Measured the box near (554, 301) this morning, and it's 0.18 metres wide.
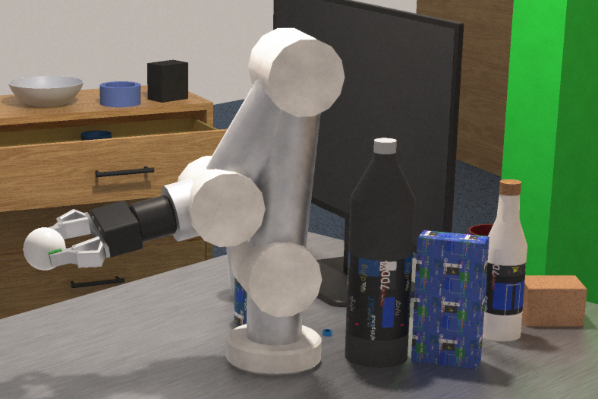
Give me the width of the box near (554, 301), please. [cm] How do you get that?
True span ~ 18.0 cm, as given
Answer: 18.0 cm
